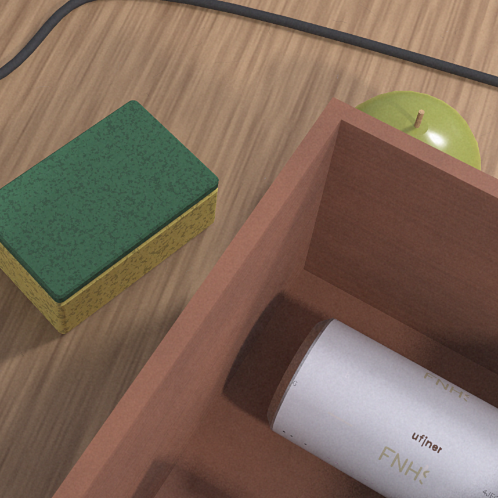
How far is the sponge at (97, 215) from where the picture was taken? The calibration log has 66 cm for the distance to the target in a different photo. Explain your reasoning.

True size ≈ 9.9 cm
Edge pixels: (10, 277), (184, 146)
Apparent size = √((184 - 10)² + (277 - 146)²) = 218 px
Focal length ≈ 1160 px
Distance from the camera = focal length · true size / apparent size = 1160 · 9.9 / 218 = 52.7 cm
